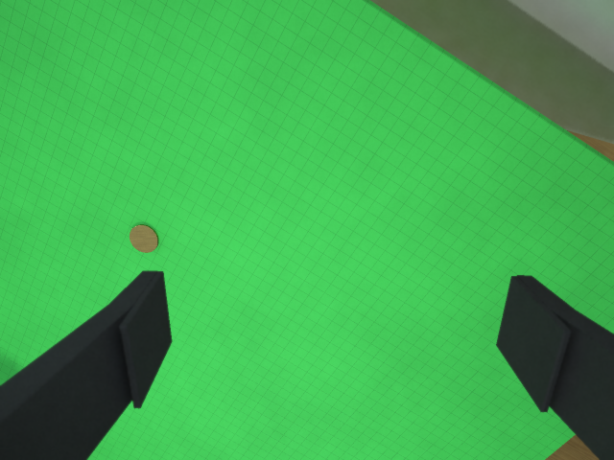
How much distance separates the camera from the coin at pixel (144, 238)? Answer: 31 cm.
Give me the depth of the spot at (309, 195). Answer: 28.4 cm.
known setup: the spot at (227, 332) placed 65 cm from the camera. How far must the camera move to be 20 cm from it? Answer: 45 cm.
